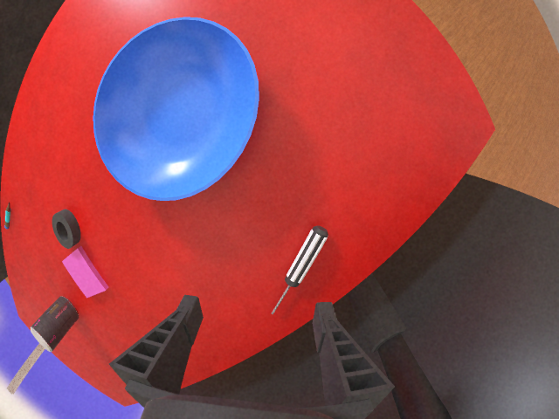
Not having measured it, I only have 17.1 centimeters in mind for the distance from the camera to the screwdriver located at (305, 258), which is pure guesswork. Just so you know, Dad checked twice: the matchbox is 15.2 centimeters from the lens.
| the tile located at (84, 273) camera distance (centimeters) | 24.5 |
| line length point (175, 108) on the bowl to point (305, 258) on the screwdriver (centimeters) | 20.5 |
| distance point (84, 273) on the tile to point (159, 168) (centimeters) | 25.3 |
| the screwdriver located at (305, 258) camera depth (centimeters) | 22.3 |
